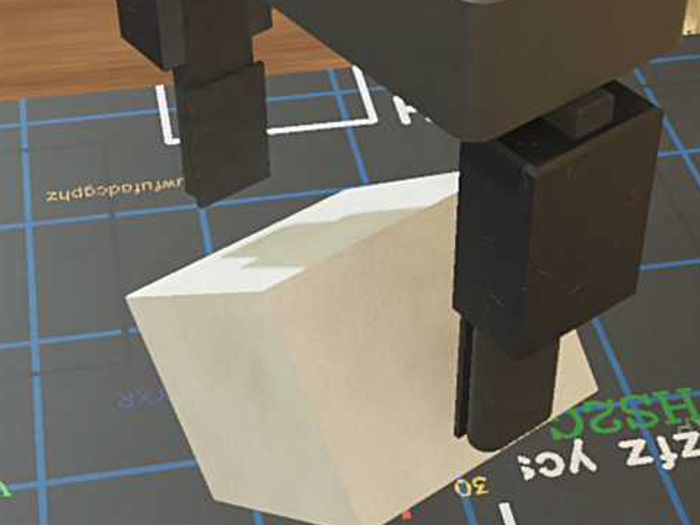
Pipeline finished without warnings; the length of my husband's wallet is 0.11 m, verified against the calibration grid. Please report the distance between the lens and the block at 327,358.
about 0.312 m
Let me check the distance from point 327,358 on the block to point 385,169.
about 0.236 m
